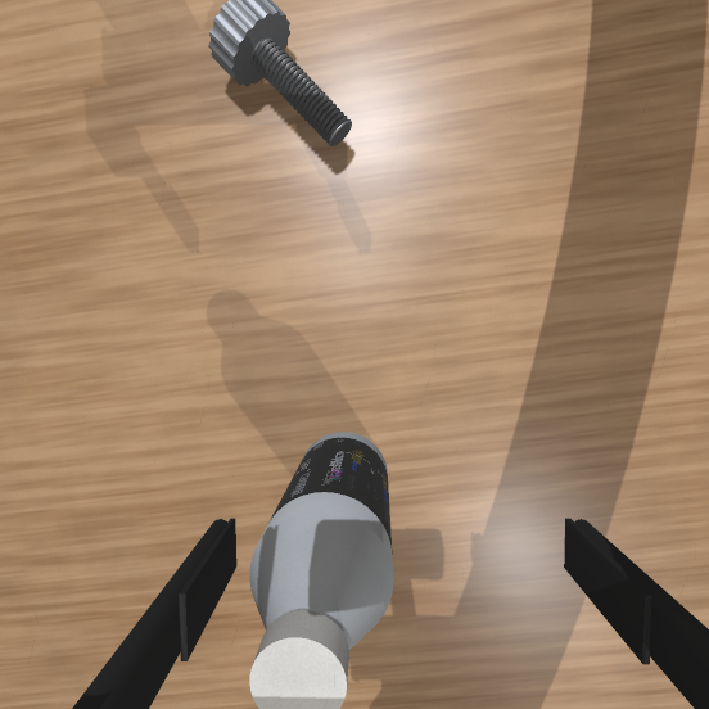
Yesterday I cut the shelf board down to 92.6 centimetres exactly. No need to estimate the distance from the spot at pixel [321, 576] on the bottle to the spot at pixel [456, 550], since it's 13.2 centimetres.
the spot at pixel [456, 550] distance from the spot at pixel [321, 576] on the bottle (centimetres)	13.2
